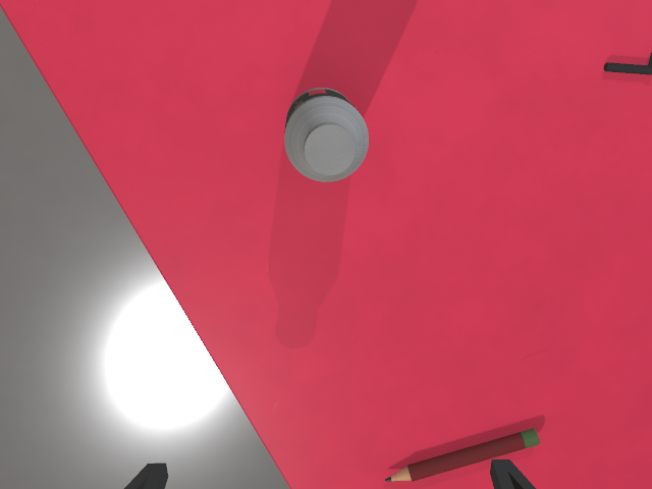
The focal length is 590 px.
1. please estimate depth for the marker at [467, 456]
approx. 21.6in
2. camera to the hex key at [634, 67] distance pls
approx. 17.6in
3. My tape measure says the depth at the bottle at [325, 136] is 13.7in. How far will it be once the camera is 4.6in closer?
9.1in
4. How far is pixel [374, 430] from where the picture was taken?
approx. 21.7in
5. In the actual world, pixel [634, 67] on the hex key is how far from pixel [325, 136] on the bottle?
approx. 10.5in
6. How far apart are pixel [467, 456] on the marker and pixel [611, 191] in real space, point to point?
approx. 10.7in
